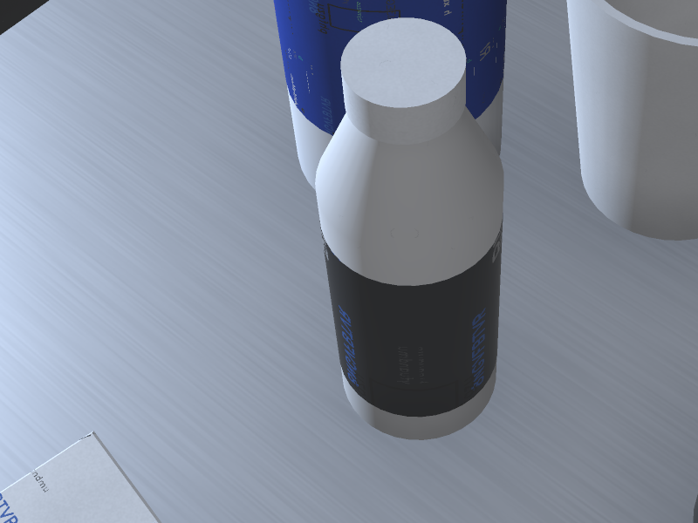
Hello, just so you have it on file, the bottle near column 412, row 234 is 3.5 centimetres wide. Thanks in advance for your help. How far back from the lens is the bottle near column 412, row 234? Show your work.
True size = 3.5 cm (your figure)
Endpoints: (320, 225), (502, 231)
Size in the image = sqrt((502 - 320)^2 + (231 - 225)^2) = 182 px
Focal length: about 1300 px
Depth = focal length * true size / size in the image = 1300 * 3.5 / 182 = 25.0 cm
